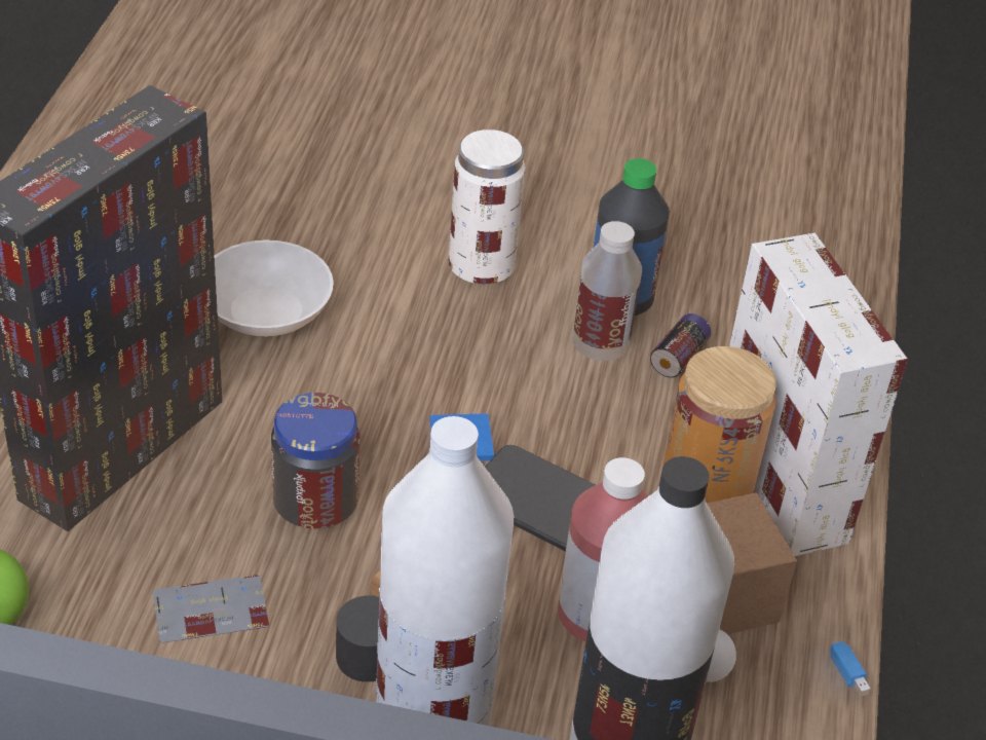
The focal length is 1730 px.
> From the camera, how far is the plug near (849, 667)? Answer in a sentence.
The plug near (849, 667) sits about 136.1 cm away.
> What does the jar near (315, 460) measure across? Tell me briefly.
Around 7.1 cm, I'd say.
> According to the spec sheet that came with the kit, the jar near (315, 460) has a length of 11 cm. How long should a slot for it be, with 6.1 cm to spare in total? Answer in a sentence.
Going by the figure you gave, it's 17.1 cm.
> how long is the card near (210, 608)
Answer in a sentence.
It's 8.3 cm long.
